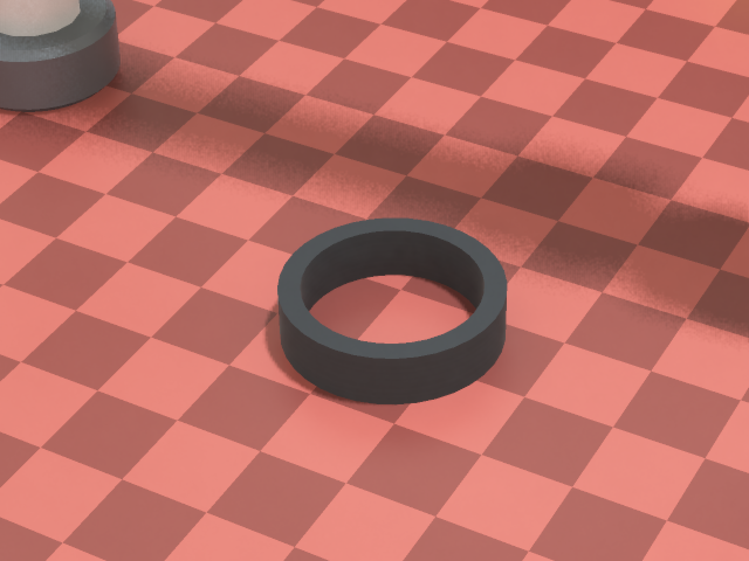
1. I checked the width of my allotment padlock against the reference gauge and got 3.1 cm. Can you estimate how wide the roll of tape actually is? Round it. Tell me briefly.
Something like 9 cm.
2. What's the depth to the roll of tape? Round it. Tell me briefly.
78 cm from the camera.
